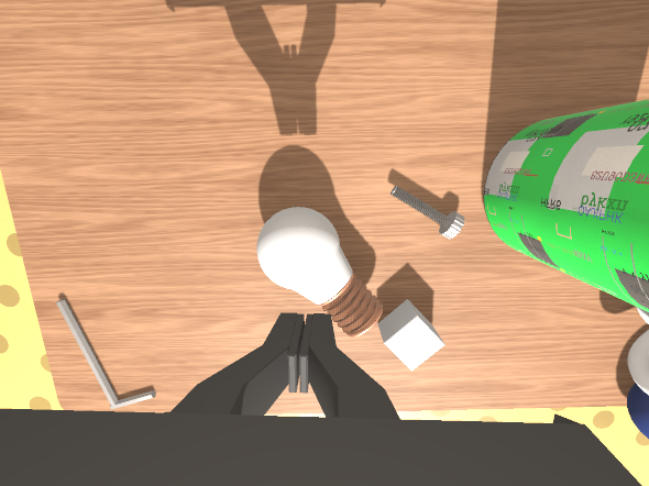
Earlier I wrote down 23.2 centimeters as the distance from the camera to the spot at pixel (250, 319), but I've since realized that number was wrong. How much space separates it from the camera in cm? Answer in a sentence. The distance between the lens and the spot at pixel (250, 319) is 20.8 centimeters.
